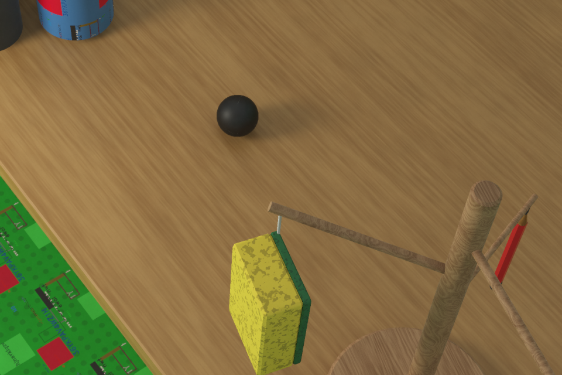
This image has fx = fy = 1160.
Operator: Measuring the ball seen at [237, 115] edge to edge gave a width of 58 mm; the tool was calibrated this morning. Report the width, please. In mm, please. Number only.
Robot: 58
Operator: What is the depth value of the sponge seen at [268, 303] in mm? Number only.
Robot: 1097
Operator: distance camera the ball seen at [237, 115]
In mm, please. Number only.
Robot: 1601
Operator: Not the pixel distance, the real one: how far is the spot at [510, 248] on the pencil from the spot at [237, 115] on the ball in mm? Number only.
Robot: 450
